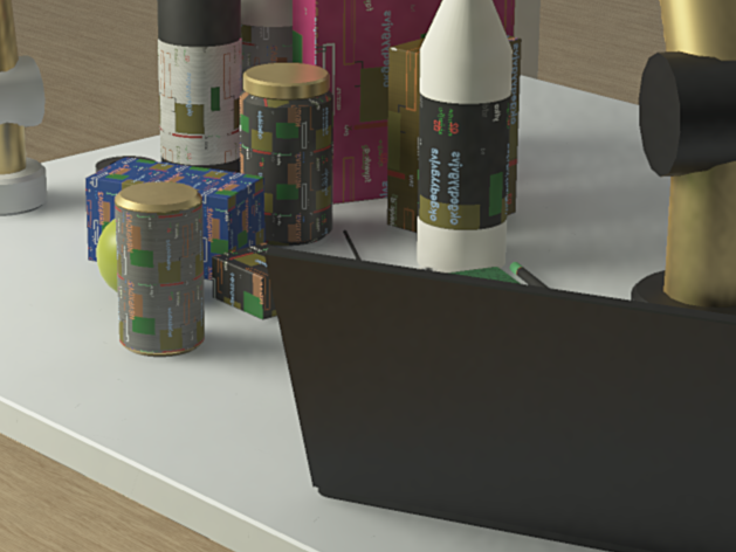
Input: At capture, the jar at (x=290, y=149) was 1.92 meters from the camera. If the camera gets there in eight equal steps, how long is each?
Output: 0.24 meters
